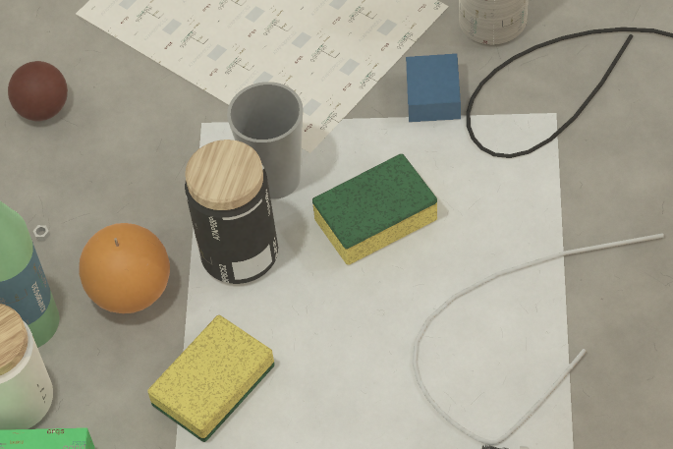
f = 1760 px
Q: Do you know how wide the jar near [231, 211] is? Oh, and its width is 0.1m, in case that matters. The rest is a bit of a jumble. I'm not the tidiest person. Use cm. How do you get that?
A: Physical span ~ 10.0 cm (as stated)
Answer: 10.0 cm
